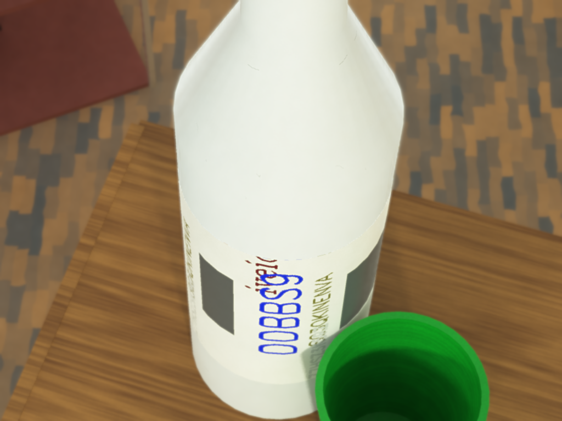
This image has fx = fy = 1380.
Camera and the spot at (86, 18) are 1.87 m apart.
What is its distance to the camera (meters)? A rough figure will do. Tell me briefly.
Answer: The camera is 1.87 m from the spot at (86, 18).
